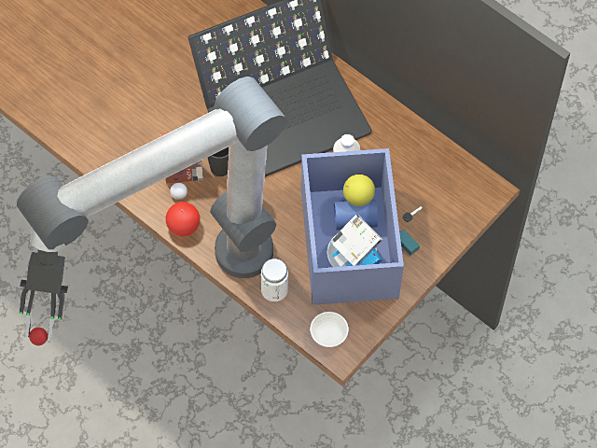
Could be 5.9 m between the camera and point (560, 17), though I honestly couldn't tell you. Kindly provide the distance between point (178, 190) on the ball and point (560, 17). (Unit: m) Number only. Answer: 1.79
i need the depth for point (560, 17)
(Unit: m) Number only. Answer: 5.65
